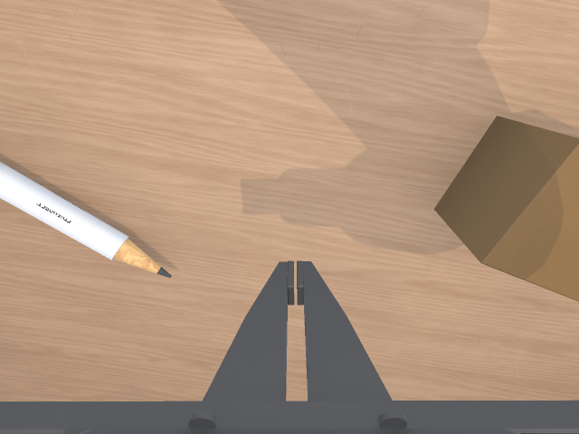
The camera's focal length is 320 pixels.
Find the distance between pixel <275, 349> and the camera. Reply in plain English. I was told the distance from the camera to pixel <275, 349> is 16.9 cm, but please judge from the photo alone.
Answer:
7.9 cm or so.
